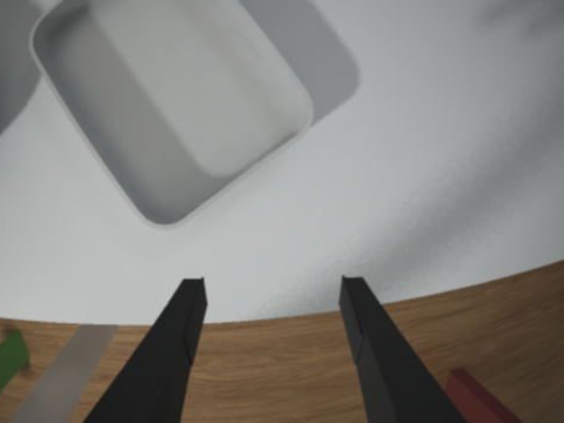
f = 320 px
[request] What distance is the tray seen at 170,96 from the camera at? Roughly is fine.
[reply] 25cm
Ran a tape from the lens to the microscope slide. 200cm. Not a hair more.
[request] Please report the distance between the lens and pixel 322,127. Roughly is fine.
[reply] 28cm
